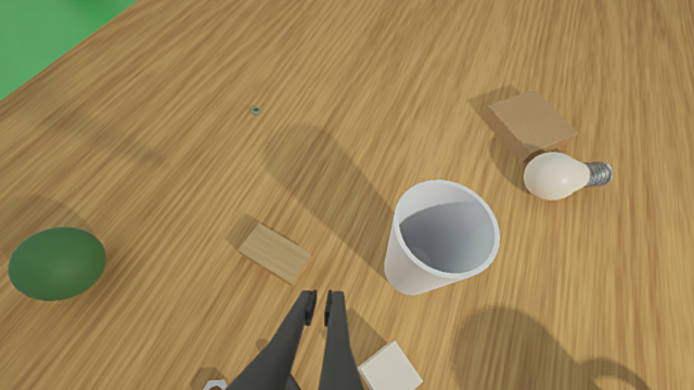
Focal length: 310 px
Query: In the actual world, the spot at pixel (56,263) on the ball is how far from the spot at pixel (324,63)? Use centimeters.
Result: About 34.2 centimetres apart.
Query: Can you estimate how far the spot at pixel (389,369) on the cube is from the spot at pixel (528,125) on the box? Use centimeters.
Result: Somewhere around 29.7 centimetres.
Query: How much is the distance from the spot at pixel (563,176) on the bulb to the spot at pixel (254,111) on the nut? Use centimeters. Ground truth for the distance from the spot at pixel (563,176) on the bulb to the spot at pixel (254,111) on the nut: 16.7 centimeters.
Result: Straight line: 16.7 centimetres.
